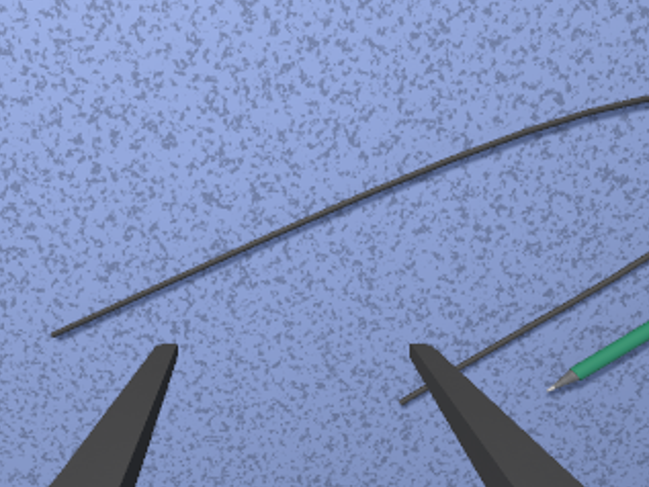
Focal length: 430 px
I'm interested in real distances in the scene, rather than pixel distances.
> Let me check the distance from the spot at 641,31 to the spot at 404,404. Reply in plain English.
roughly 246 millimetres
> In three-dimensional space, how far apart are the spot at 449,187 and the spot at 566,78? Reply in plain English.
82 millimetres
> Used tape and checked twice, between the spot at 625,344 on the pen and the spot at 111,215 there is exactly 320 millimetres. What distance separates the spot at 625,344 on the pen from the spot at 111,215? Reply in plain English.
No need to estimate: it's 320 millimetres.
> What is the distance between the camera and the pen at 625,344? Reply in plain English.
That's 302 millimetres.
